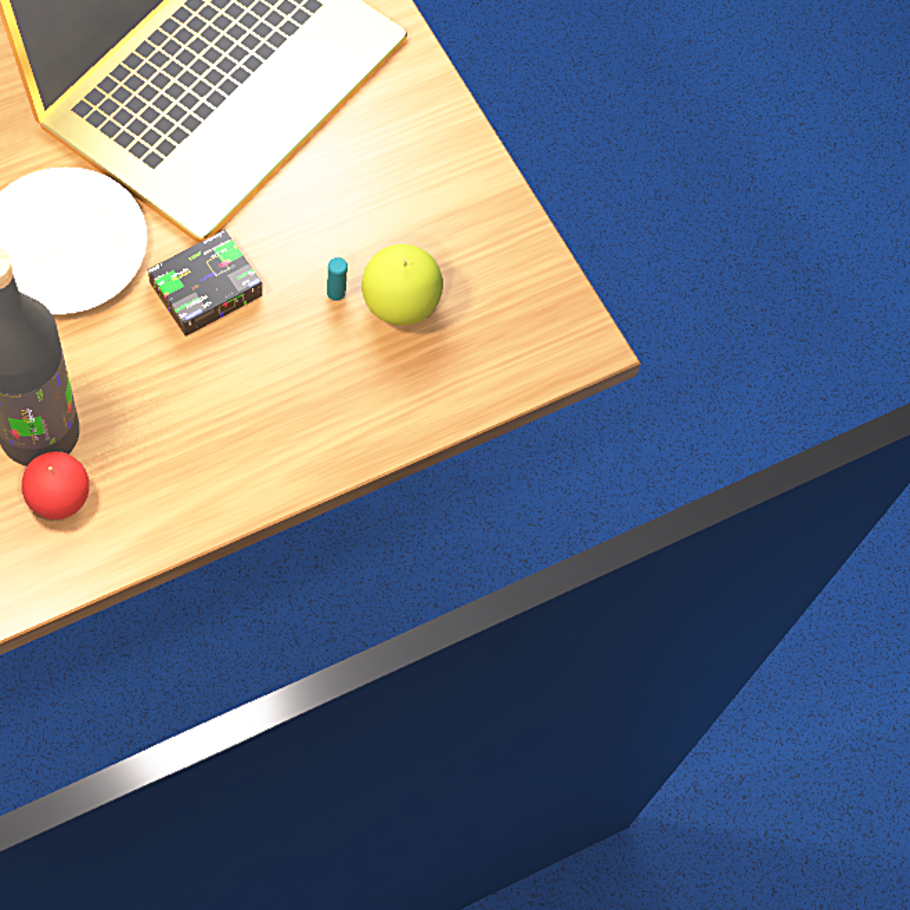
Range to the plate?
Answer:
1.71m
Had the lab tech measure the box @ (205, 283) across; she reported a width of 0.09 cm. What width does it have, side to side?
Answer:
Roughly 0.09m. The 0.09 cm figure must have the wrong number or unit.
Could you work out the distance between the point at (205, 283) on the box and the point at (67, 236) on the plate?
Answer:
0.15m
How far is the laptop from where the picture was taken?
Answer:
1.8m
